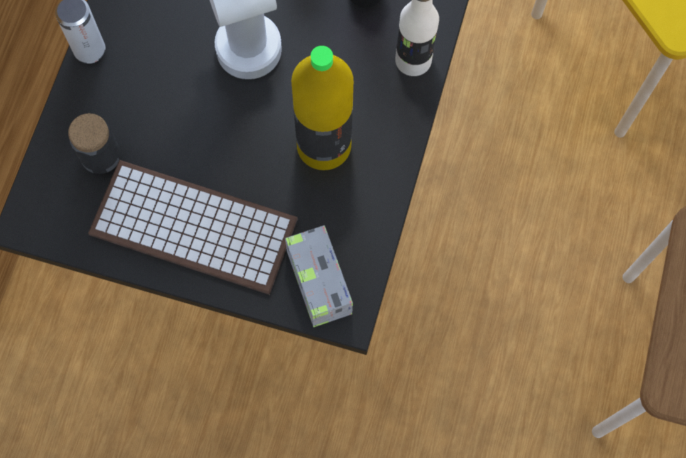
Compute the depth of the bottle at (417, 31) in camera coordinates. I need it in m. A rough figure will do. 1.7m
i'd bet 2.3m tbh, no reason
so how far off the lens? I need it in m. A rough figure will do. 1.7m
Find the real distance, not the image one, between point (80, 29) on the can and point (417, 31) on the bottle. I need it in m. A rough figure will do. 0.5m
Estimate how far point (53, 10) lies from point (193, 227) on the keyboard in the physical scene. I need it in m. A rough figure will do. 1m
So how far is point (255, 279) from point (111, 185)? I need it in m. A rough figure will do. 0.3m
